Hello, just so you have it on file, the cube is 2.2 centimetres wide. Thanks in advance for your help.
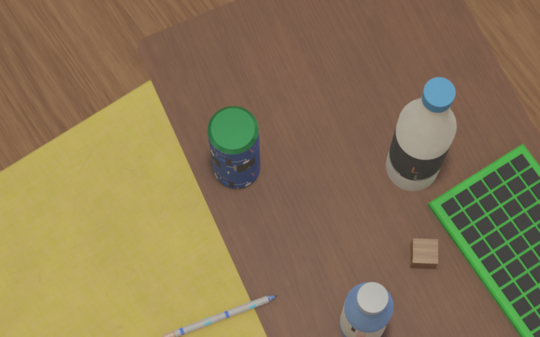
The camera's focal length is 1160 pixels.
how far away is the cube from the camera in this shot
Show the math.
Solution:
Real span = 2.2 cm (from the question)
Endpoints: (410, 253), (437, 253)
Span in the image = 437 - 410 = 27 px
Distance from the camera = focal length * real span / span in the image = 1160 * 2.2 / 27 = 94.5 cm
